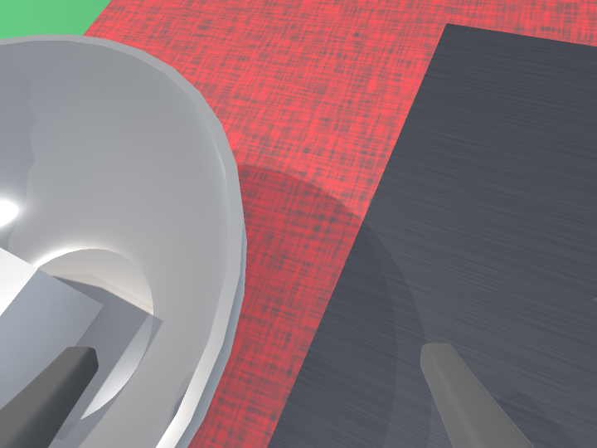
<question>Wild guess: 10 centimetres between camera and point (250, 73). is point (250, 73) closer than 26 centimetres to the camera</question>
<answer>Yep.</answer>
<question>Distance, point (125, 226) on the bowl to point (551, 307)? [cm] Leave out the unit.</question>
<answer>16</answer>
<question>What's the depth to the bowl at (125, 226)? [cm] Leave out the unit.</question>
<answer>17</answer>
